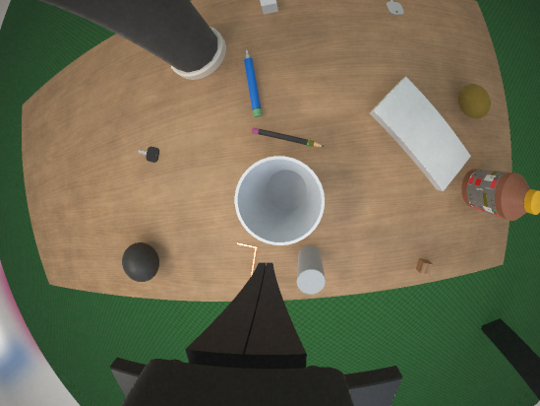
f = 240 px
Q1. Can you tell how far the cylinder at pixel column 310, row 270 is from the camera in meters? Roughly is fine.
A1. 0.27

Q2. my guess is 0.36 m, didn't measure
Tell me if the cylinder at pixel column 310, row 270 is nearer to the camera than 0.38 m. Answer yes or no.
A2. Yes.

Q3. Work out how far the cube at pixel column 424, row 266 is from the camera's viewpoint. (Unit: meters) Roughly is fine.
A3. 0.31

